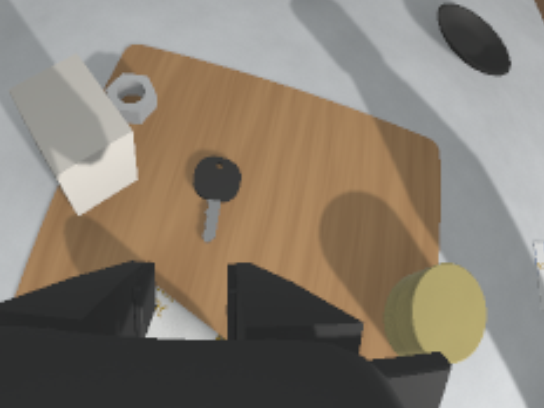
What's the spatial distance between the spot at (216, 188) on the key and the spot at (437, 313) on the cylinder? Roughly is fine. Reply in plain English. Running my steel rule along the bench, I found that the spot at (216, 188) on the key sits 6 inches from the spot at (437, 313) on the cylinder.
Going straight from the spot at (216, 188) on the key to the spot at (437, 313) on the cylinder covers 6 inches.

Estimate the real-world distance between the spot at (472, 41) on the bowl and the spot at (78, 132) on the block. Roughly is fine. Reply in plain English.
From the spot at (472, 41) on the bowl to the spot at (78, 132) on the block it is 16 inches.

